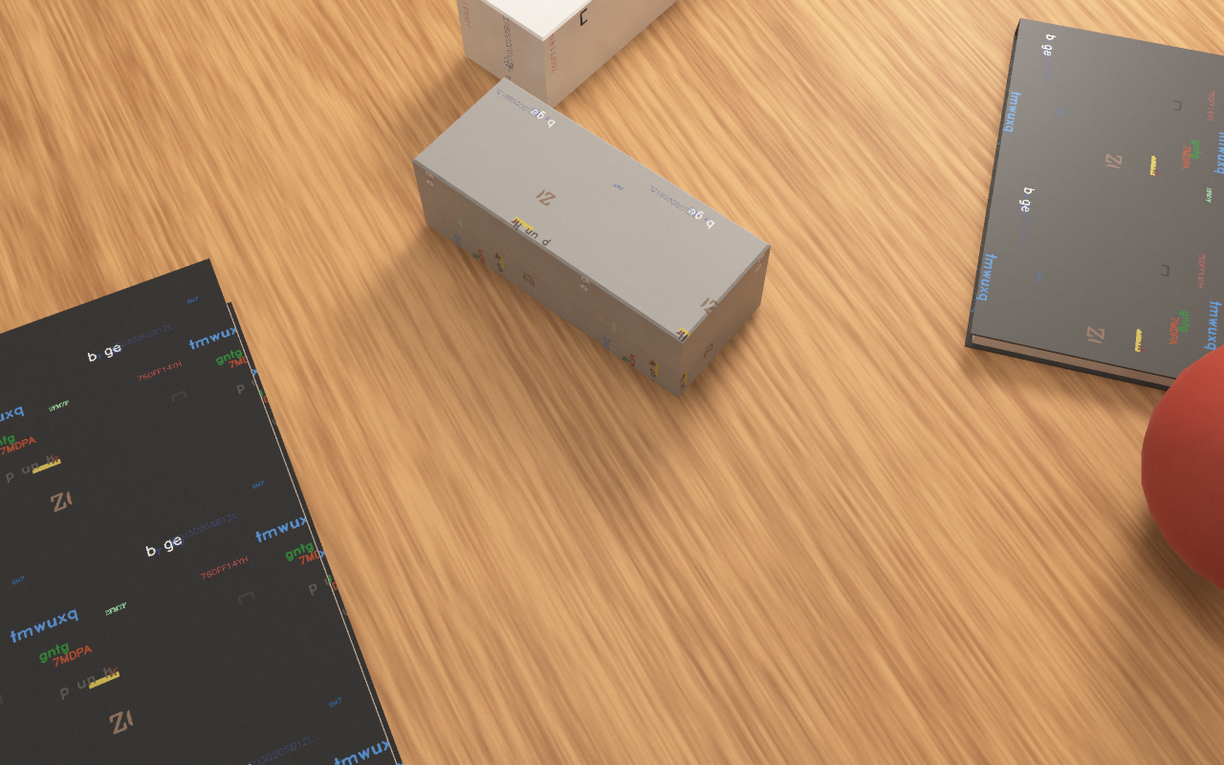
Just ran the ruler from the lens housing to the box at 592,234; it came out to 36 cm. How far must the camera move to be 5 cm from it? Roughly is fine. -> It works out to 31 cm.
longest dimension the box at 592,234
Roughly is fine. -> It's 10 cm long.
